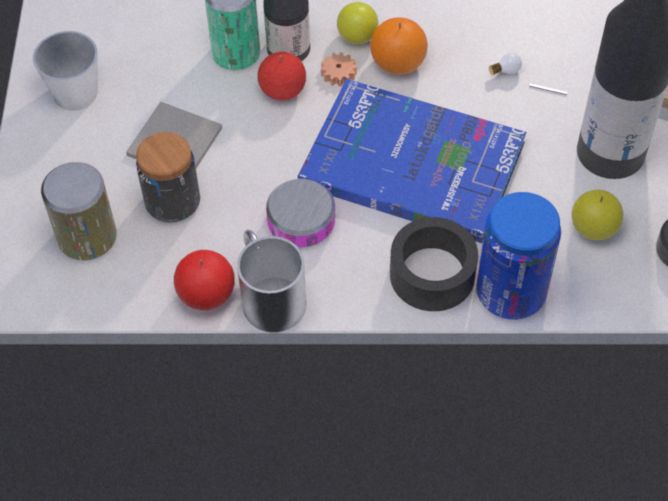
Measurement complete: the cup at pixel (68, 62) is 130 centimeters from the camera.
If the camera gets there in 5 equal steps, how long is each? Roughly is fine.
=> That comes to 26 centimeters.
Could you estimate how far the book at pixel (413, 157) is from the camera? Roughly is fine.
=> The camera depth at the book at pixel (413, 157) is 124 centimeters.
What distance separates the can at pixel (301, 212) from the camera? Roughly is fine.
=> The can at pixel (301, 212) sits 120 centimeters from the camera.
